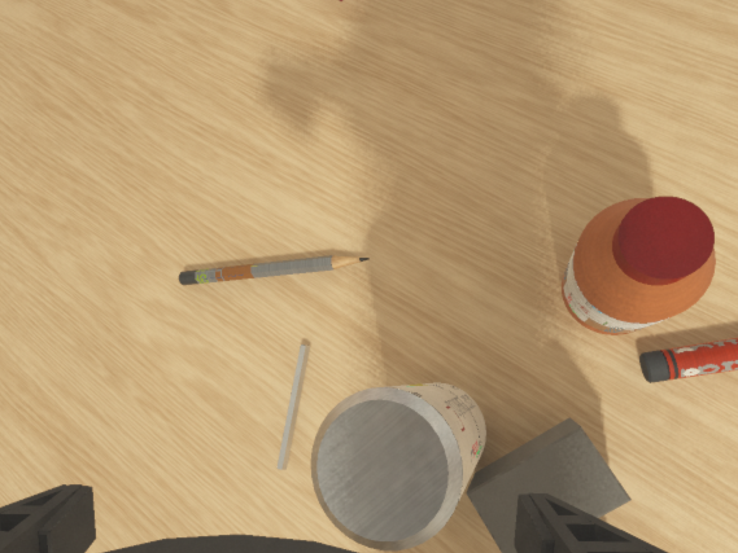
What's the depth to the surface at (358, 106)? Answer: Approx. 348 mm.
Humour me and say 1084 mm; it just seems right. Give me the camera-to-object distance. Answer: Approx. 348 mm.
